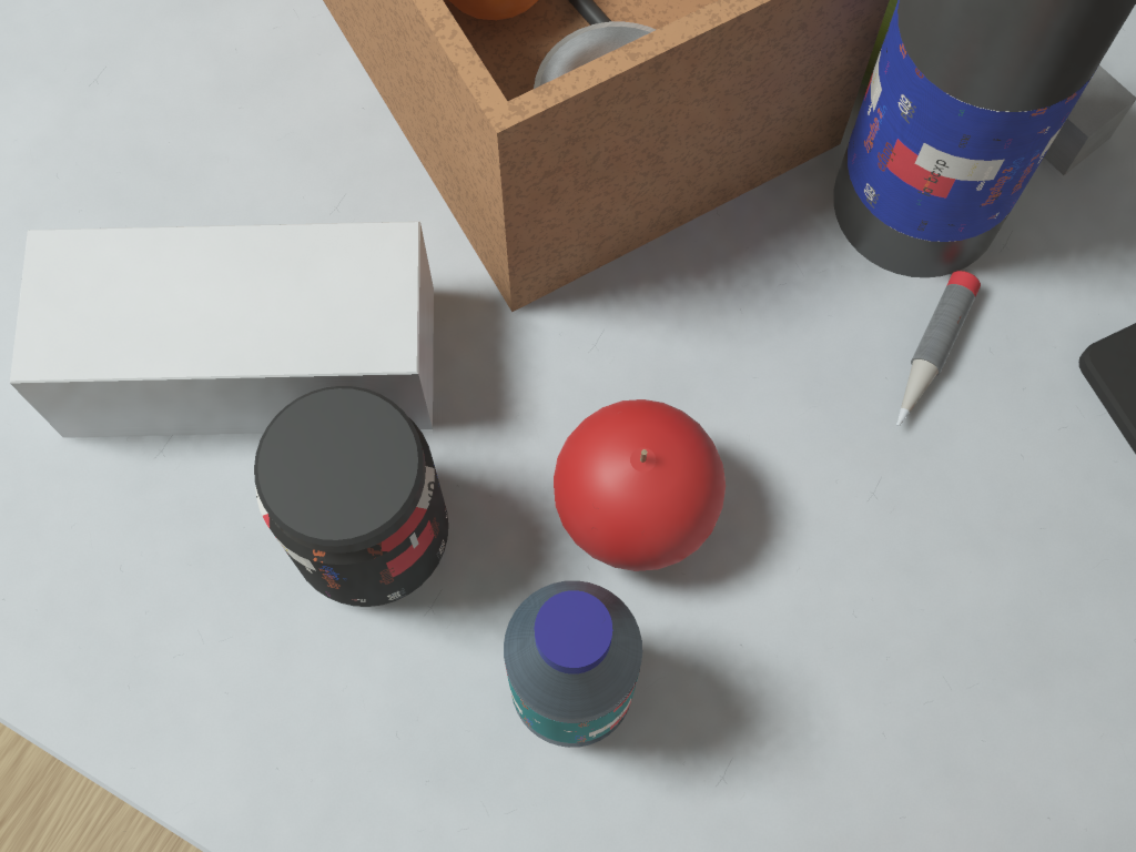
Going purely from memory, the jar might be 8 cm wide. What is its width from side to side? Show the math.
Depth ≈ 59.5 cm
Endpoints: (281, 546), (427, 443)
Apparent size = √((427 - 281)² + (546 - 443)²) = 179 px
Focal length ≈ 1430 px
True size = depth · apparent size / focal length = 59.5 · 179 / 1430 = 7.4 cm
